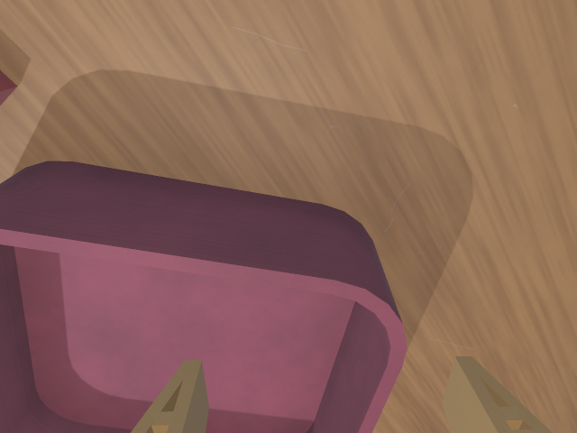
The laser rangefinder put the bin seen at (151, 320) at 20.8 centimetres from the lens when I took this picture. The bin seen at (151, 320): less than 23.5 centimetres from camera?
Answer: Yes
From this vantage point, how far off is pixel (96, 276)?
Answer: 19.5 centimetres
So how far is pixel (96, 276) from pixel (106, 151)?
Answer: 6.5 centimetres
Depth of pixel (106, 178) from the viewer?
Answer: 16.2 centimetres
